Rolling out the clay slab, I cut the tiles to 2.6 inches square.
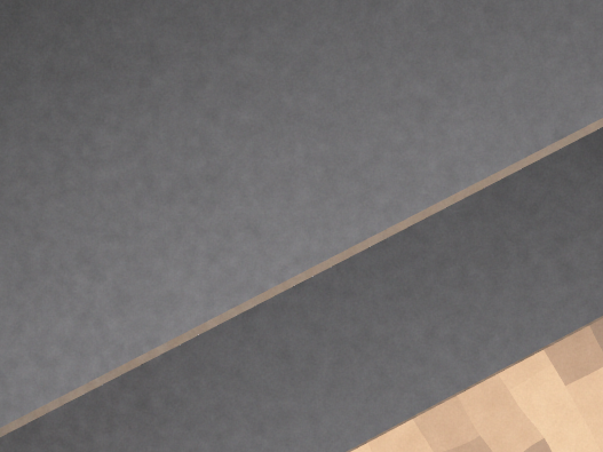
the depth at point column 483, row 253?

Roughly 21.6 inches from the viewpoint.

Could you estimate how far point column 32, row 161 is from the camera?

The depth is 11.2 inches.

